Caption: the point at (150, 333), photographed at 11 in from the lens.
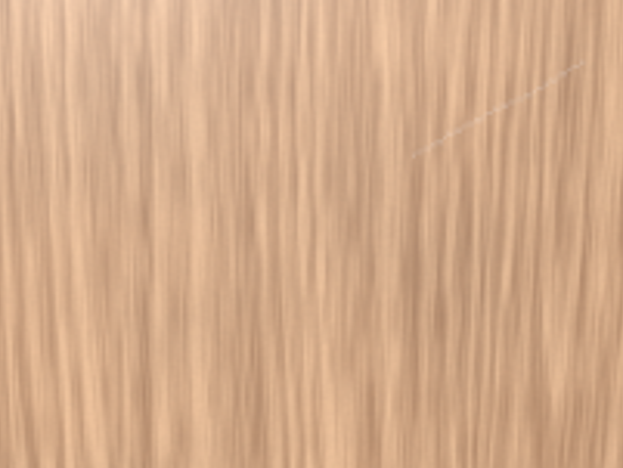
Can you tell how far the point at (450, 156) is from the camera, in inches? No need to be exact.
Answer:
10
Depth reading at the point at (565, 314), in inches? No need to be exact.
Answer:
11
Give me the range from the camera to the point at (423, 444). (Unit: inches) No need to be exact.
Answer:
11
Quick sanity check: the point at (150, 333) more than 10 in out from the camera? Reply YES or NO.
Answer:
YES
